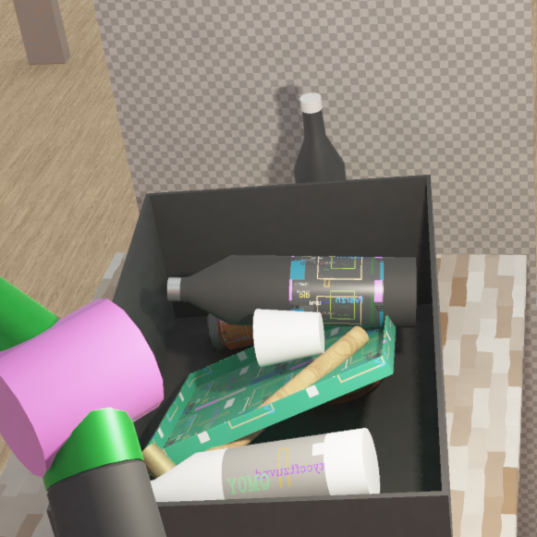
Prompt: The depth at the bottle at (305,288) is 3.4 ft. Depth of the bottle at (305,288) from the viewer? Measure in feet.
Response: 3.4 ft

